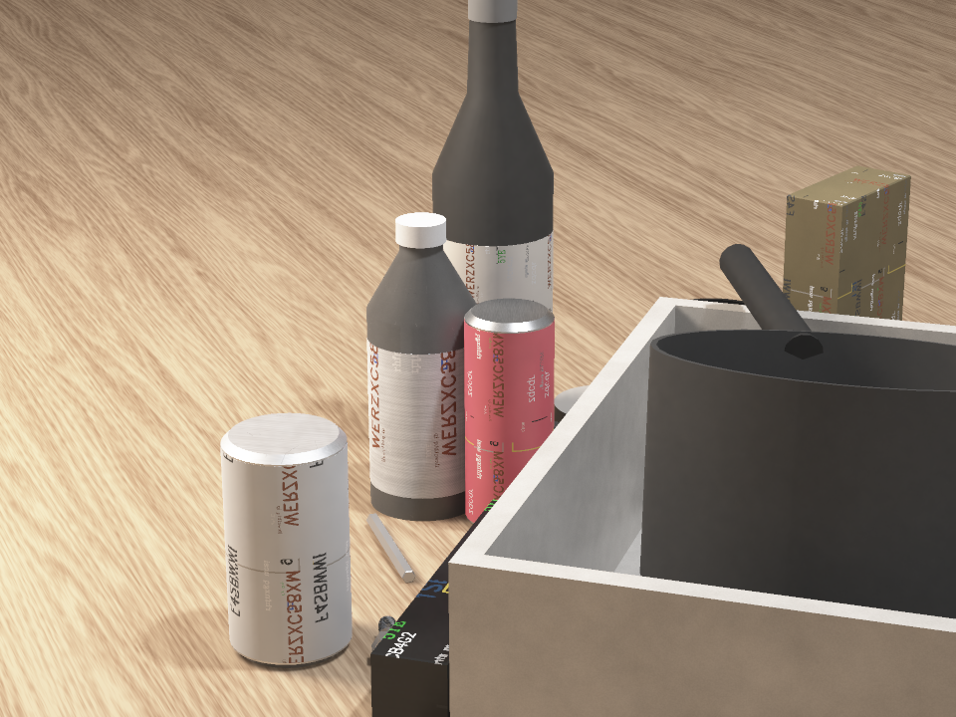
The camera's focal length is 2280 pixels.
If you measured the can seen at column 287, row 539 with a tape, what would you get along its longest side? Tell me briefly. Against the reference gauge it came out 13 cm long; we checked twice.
Using the given value, 13 cm.
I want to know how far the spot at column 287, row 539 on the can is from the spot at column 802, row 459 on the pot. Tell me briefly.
Straight line: 28.1 cm.
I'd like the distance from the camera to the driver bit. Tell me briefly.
The depth is 129.1 cm.
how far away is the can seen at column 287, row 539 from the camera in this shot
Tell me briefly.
Depth: 114.2 cm.
